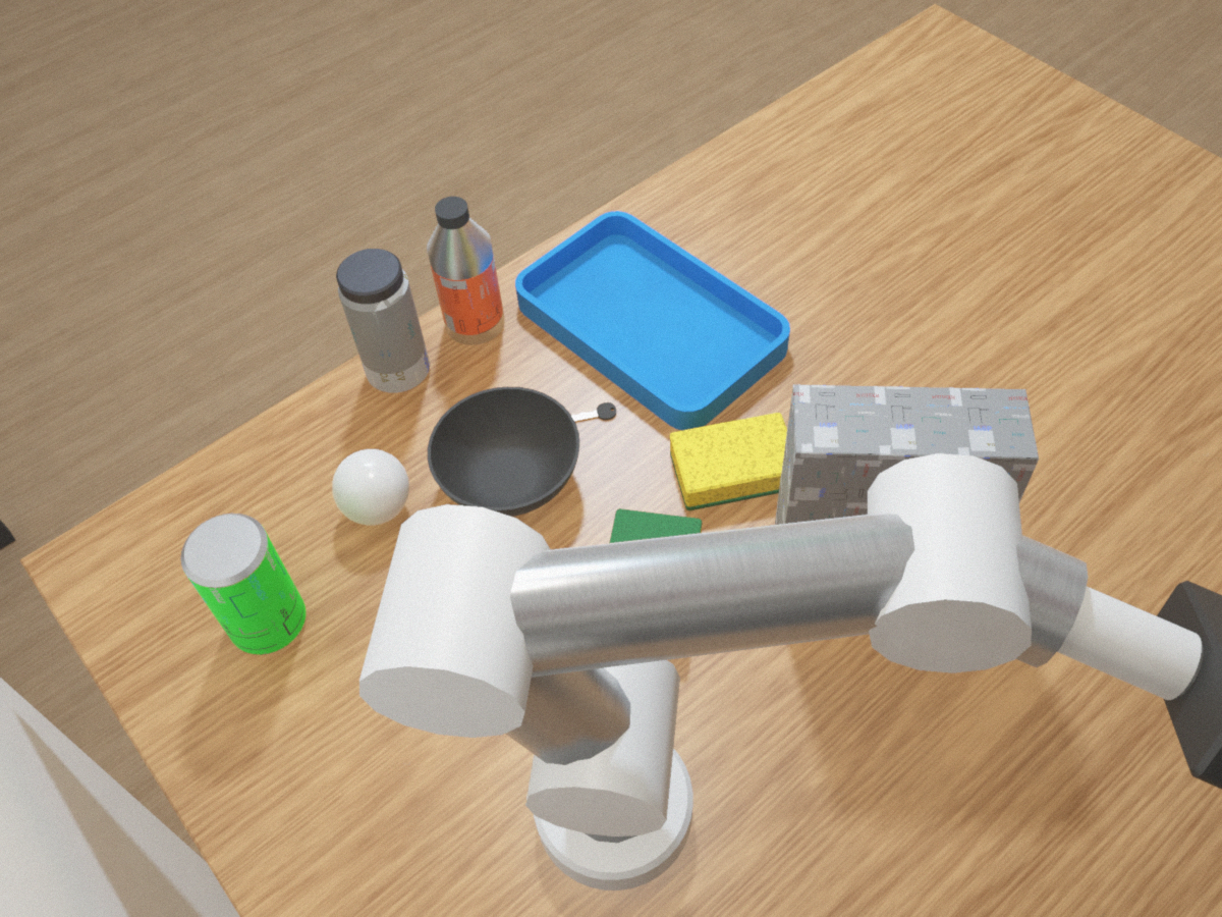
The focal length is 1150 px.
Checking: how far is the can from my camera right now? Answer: 864 mm
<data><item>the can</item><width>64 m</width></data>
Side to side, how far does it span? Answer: About 64 mm, going by the photo. Is 64 m a typo?
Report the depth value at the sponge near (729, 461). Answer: 1009 mm
